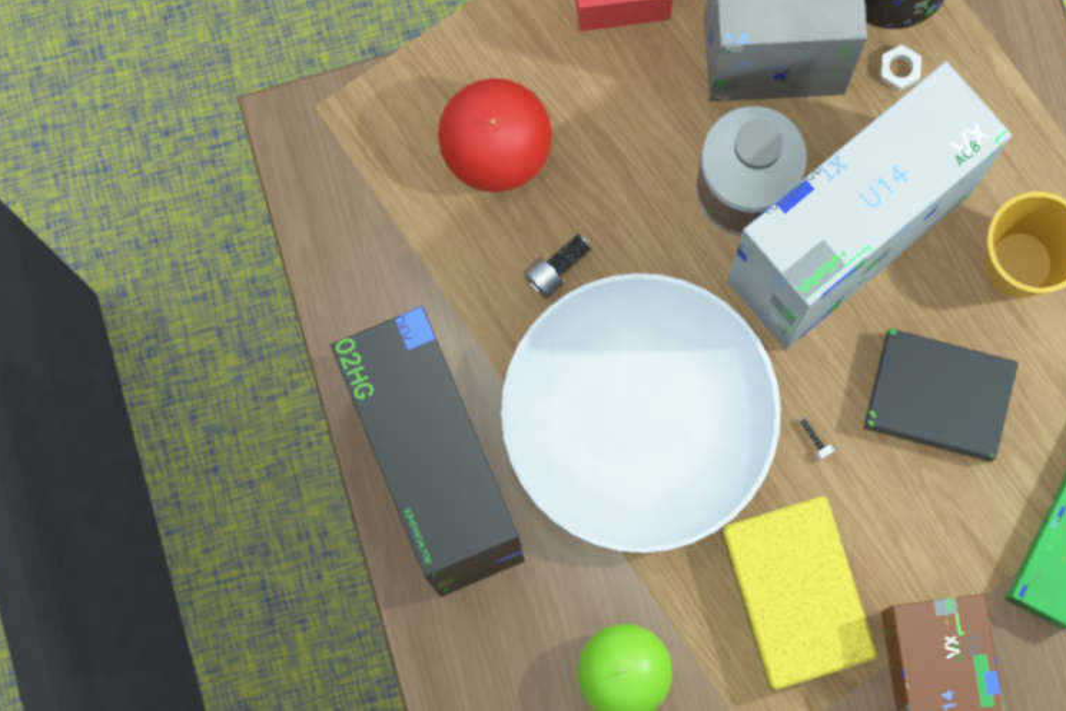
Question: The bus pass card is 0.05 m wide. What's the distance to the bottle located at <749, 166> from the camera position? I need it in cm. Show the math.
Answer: Real size ≈ 6.2 cm
Endpoints: (712, 128), (776, 201)
Size in the image = √((776 − 712)² + (201 − 128)²) = 97 px
Focal length ≈ 3050 px
Distance = focal length × real size / size in the image = 3050 × 6.2 / 97 = 194.9 cm
